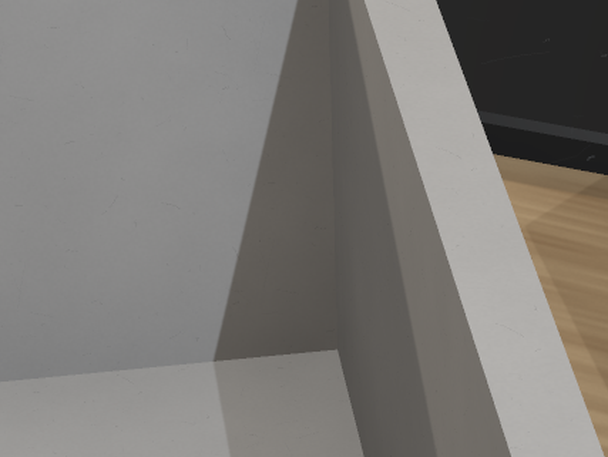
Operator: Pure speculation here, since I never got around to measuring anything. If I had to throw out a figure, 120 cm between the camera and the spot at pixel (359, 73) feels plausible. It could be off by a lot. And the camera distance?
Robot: Measured from the camera, the spot at pixel (359, 73) is 54.7 cm away.
